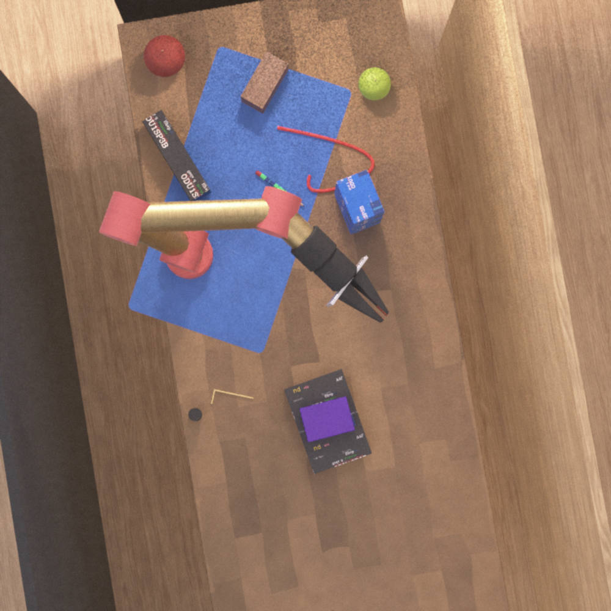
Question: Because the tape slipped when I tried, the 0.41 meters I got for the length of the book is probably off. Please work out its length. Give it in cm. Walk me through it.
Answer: Distance from the camera ≈ 327.1 cm
Opposite edges: (313, 379), (343, 463)
Span in pixels = √((343 - 313)² + (463 - 379)²) = 89 px
Focal length ≈ 1640 px
Actual span = distance from the camera × span in pixels / focal length = 327.1 × 89 / 1640 = 17.8 cm
